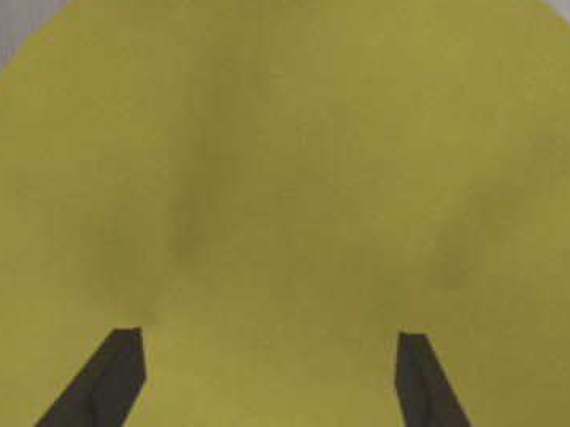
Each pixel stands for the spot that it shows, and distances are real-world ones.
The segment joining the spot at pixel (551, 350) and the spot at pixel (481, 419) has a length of 1.4 inches.
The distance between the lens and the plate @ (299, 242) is 6.5 inches.
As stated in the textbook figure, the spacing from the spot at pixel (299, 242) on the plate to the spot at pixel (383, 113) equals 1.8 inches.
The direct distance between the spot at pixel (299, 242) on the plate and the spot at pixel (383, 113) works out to 1.8 inches.
